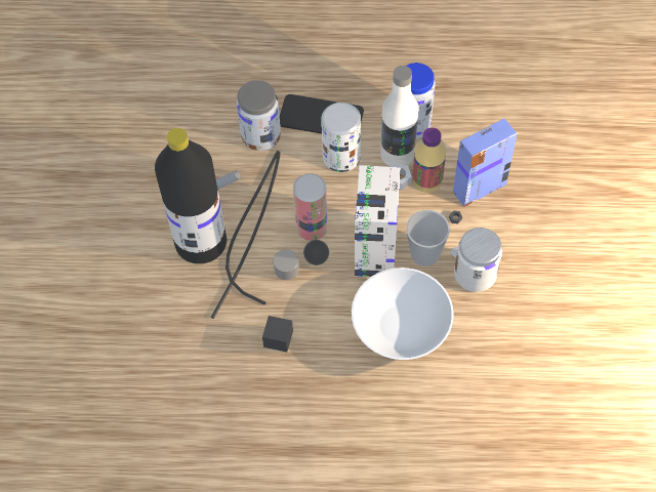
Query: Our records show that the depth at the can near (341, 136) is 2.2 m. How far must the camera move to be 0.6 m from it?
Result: 1.6 m
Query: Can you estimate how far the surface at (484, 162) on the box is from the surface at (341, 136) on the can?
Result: 0.27 m
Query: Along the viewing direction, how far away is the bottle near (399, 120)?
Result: 2.18 m
